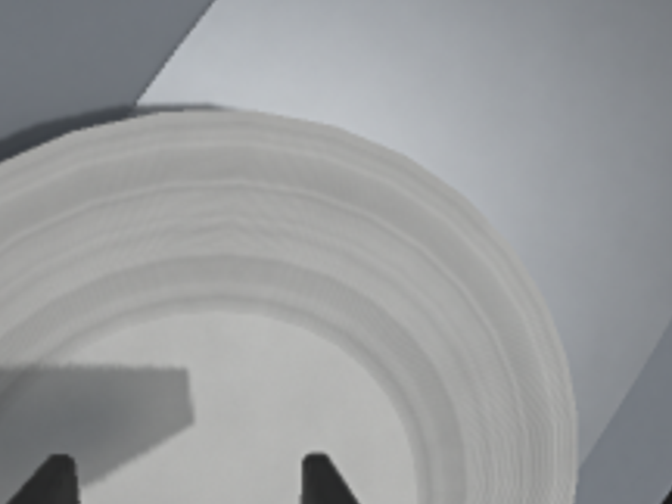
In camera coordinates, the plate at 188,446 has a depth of 224 mm.
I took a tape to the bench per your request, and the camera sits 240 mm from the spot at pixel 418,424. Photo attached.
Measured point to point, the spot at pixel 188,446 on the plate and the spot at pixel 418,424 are 72 mm apart.
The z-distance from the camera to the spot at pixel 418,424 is 240 mm.
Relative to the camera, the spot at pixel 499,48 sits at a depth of 241 mm.
